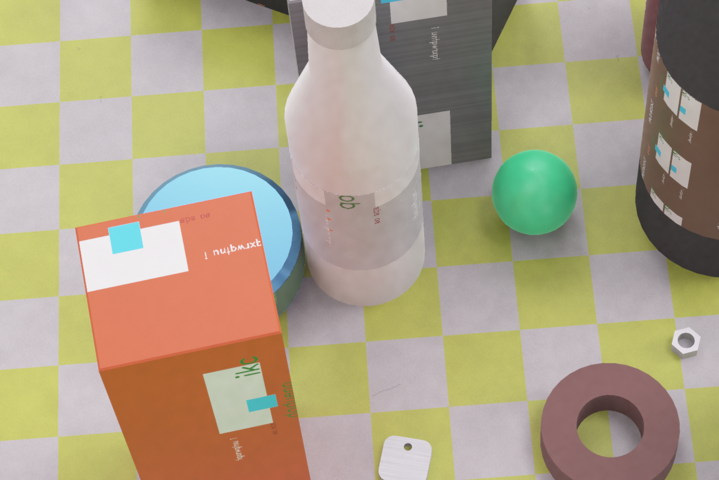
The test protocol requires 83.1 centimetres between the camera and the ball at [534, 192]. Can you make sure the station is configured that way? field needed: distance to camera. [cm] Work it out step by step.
Actual span ≈ 4.2 cm
Opposite edges: (492, 192), (577, 192)
Span in the image = 577 - 492 = 85 px
Focal length ≈ 2170 px
Distance = focal length * actual span / span in the image = 2170 * 4.2 / 85 = 107.2 cm
